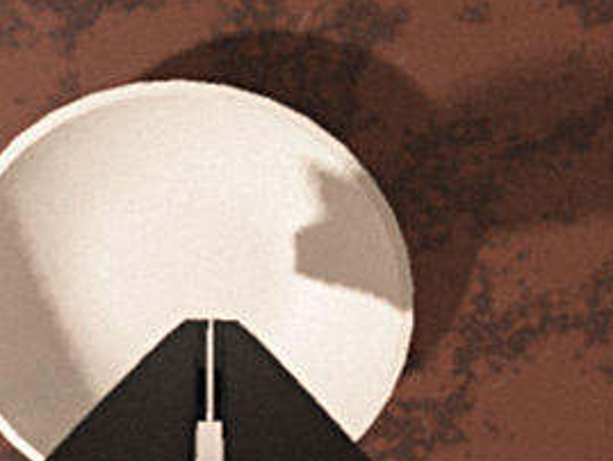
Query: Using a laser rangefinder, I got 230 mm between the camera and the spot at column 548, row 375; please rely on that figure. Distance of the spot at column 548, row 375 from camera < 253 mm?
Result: yes
